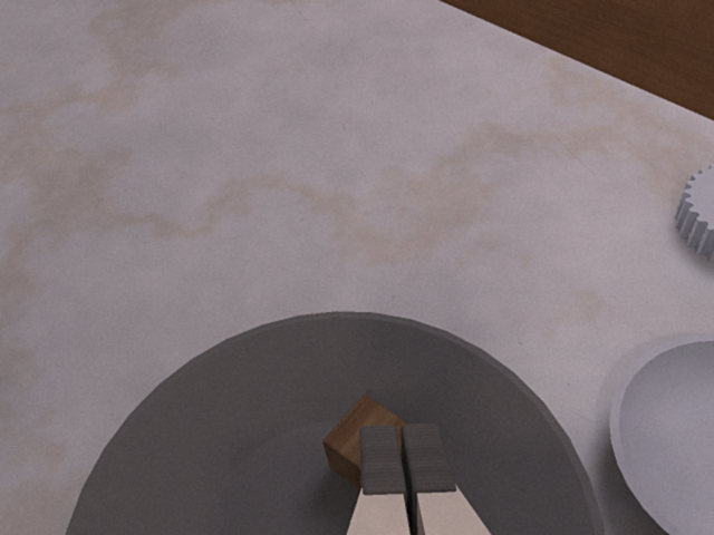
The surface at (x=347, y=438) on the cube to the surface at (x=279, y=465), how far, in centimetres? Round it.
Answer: ~3cm
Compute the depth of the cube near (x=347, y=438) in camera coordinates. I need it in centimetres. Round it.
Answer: ~23cm
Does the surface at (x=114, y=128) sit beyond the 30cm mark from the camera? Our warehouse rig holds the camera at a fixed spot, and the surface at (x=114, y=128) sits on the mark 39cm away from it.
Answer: yes
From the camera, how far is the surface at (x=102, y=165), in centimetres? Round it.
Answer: ~37cm
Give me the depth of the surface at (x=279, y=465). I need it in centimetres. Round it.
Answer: ~25cm
